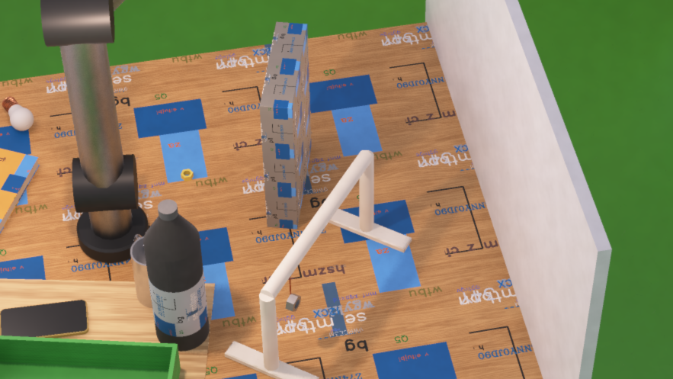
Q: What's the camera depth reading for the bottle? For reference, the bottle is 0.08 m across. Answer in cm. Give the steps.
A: True size = 8.0 cm (given)
Endpoints: (149, 279), (203, 271)
Size in the image = √((203 − 149)² + (279 − 271)²) = 55 px
Focal length ≈ 1830 px
Distance = focal length × true size / size in the image = 1830 × 8.0 / 55 = 266.2 cm
